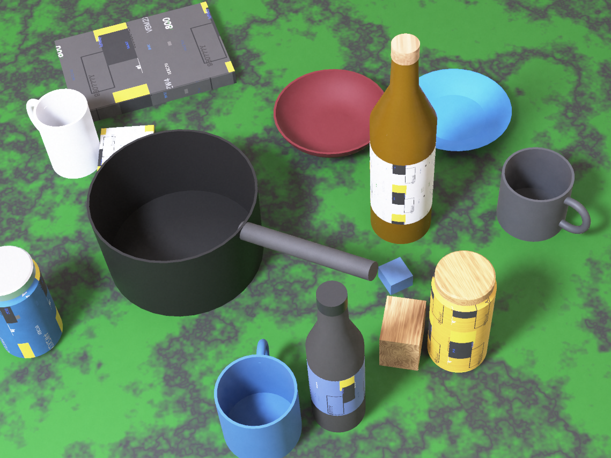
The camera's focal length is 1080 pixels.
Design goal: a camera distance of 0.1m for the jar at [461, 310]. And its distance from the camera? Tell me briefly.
Looks like 1.117m.
